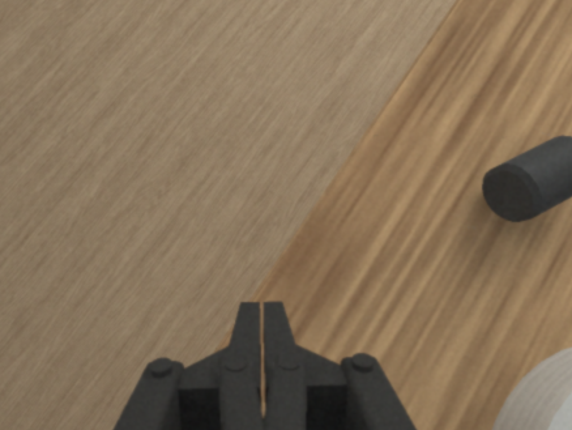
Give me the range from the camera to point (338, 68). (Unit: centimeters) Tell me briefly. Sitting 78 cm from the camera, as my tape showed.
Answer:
Along the camera's viewing axis, point (338, 68) is 78 cm out.
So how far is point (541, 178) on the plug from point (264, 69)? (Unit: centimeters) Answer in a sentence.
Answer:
As the crow flies, point (541, 178) on the plug to point (264, 69) is 69.4 cm.
